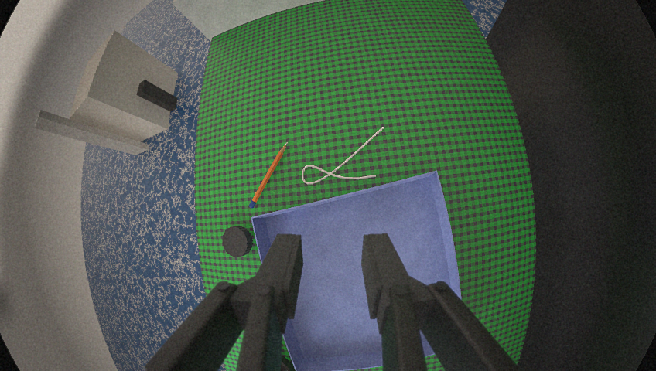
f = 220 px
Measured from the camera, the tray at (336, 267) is 13.3 inches away.
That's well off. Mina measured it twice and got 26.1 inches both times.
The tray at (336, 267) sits 26.1 inches from the camera.
